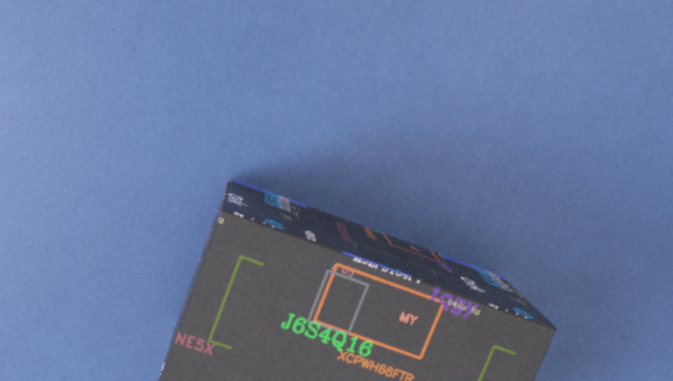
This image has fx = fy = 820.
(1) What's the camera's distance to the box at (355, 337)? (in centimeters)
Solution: 26.9
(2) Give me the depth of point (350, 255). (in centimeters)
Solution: 26.5
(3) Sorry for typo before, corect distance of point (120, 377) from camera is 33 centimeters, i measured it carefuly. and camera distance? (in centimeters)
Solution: 33
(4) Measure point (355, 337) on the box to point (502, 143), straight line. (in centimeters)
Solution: 10.7
